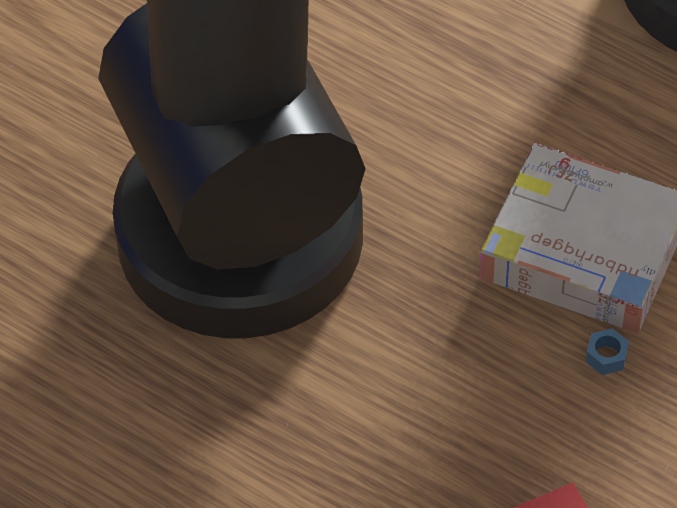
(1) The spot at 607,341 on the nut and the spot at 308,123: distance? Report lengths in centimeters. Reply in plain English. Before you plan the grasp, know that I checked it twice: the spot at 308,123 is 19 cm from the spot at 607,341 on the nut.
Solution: Using the given value, 19 cm.
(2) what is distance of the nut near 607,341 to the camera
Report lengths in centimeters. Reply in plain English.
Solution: 116 cm from the camera.
